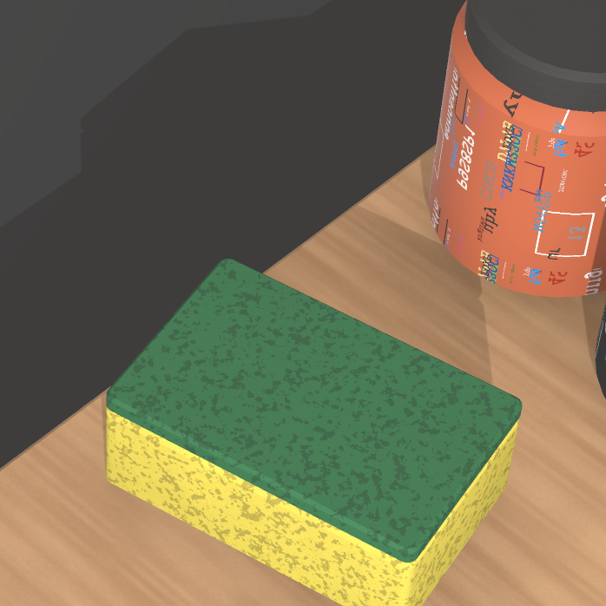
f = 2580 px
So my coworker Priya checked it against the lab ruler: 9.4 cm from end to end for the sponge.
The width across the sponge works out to 6.5 cm.
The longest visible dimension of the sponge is 9.4 cm.
